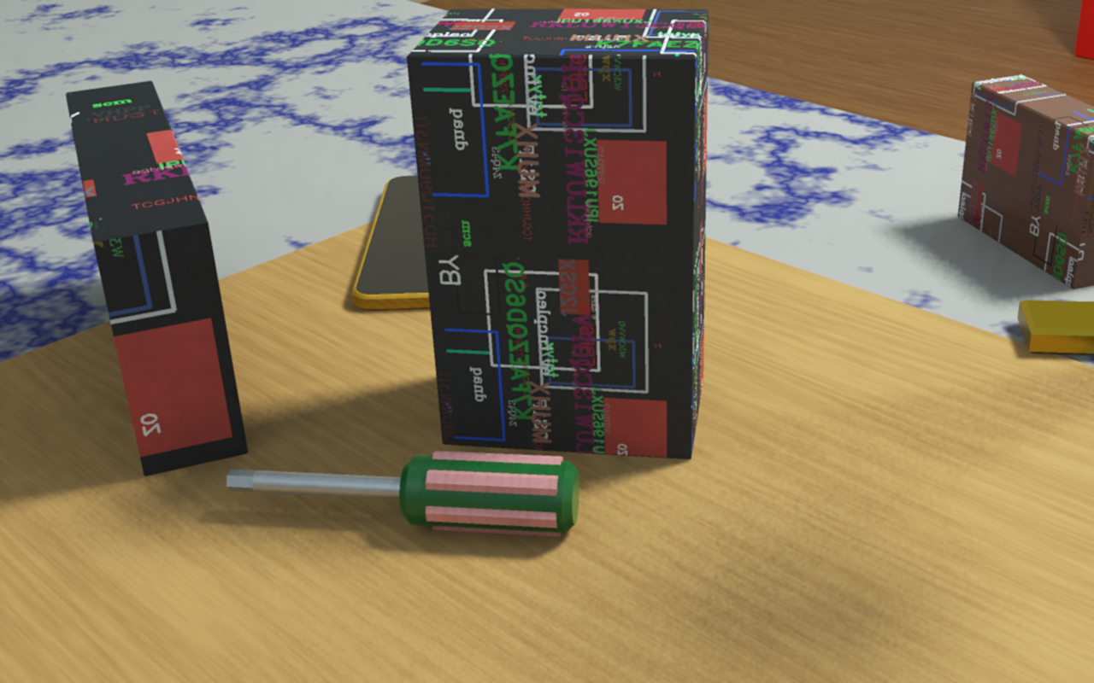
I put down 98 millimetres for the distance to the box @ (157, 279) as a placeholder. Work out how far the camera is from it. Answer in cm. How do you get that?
Real size ~ 3.9 cm
Endpoints: (103, 285), (215, 260)
Size in the image = sqrt((215 - 103)**2 + (285 - 260)**2) = 115 px
Focal length ~ 1350 px
Distance from the camera = focal length * real size / size in the image = 1350 * 3.9 / 115 = 45.8 cm
